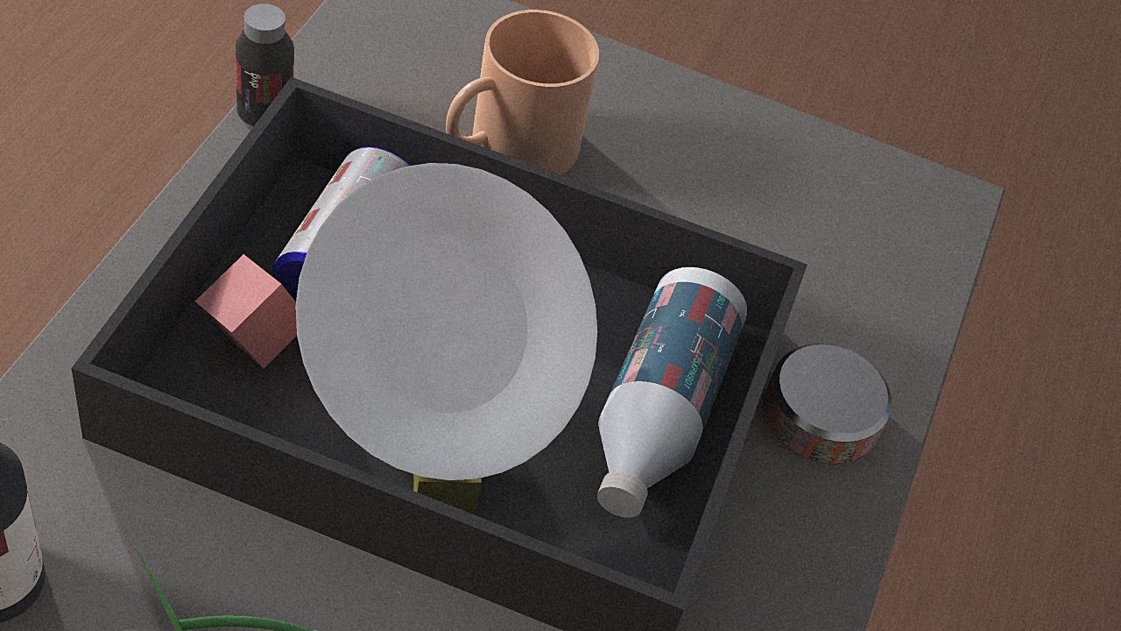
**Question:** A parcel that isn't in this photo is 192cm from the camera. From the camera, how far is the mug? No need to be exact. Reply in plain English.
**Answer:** 117cm.

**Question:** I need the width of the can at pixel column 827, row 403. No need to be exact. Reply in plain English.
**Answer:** Roughly 8cm.

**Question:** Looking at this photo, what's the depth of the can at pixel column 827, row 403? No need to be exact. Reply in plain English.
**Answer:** 108cm.

